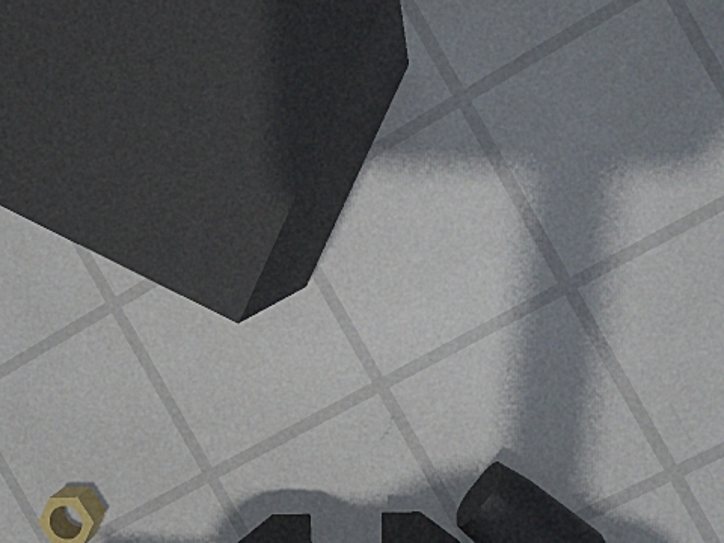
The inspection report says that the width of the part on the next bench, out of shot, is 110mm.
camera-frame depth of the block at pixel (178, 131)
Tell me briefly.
Around 76mm.
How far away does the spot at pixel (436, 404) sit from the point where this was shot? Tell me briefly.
Maybe 118mm.
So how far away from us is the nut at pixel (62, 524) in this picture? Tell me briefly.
I'd say 125mm.
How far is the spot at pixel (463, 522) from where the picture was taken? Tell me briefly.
The depth is 109mm.
